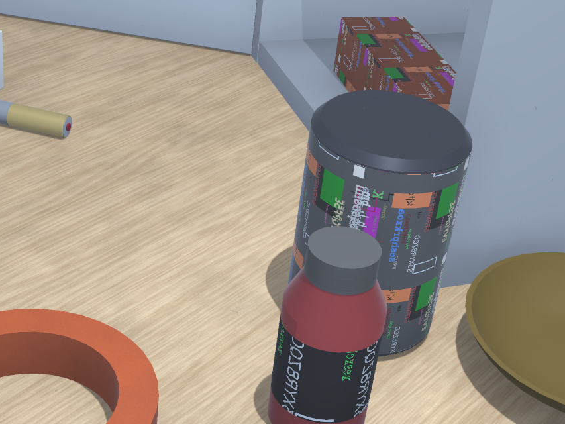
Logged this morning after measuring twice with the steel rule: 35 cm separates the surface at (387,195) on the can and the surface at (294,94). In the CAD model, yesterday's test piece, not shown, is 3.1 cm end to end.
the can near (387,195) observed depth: 59.3 cm
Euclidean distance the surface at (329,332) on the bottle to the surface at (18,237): 27.5 cm
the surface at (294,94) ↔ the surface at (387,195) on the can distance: 35 cm
